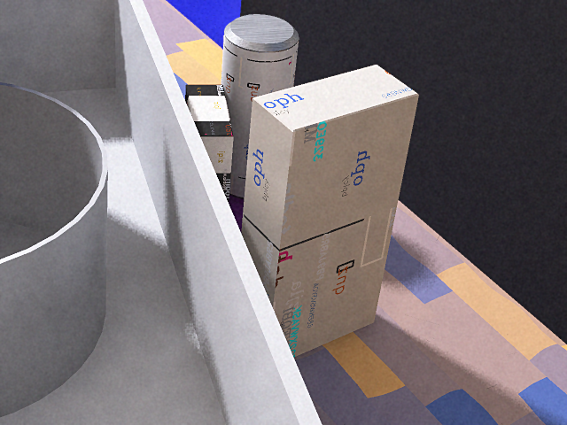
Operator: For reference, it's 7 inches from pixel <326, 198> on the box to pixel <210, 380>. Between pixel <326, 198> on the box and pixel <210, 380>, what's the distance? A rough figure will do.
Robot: 7 inches
